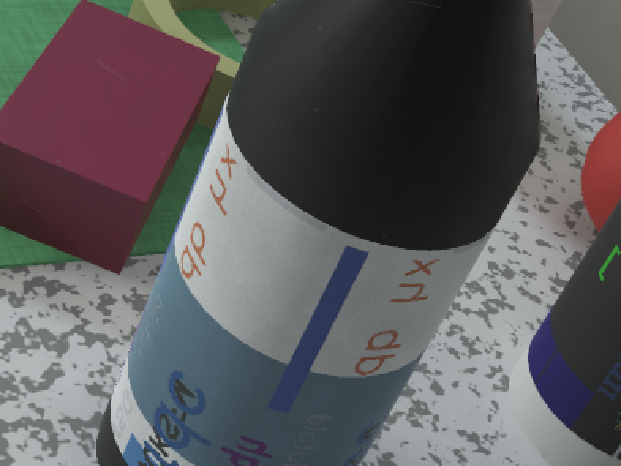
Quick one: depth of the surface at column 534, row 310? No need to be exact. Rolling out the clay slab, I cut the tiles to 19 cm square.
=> 50 cm
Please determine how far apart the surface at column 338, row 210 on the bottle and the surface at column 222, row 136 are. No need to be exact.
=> 4 cm
